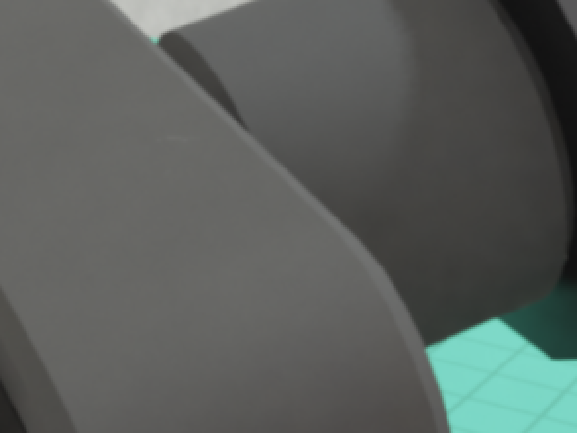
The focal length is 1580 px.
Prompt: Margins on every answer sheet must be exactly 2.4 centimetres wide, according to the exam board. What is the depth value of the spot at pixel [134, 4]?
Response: 331.9 centimetres

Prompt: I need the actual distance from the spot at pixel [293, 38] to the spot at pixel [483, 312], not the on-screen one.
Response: 4.8 centimetres

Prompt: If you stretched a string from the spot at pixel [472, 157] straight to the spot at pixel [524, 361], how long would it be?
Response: 41.6 centimetres

